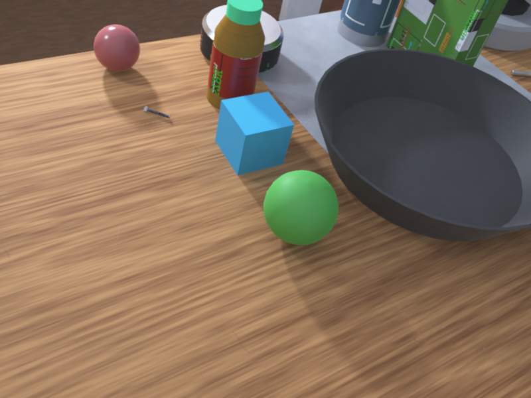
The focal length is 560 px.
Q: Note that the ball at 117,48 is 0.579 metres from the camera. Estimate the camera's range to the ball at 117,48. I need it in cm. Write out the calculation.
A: Distance = 57.9 cm (given)
Answer: 57.9 cm
